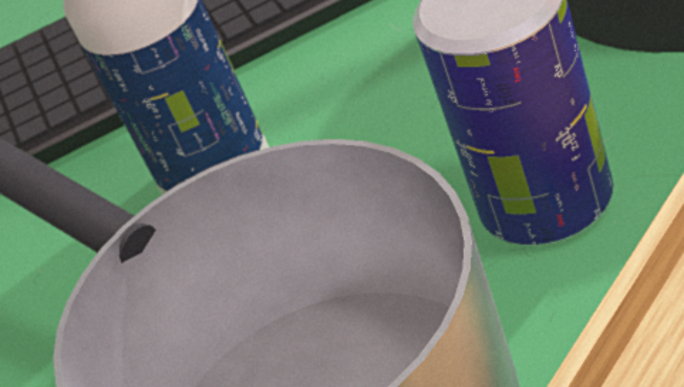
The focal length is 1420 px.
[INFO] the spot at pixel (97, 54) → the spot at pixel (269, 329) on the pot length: 15.7cm.
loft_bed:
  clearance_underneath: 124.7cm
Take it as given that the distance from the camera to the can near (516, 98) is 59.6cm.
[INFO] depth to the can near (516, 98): 59.6cm.
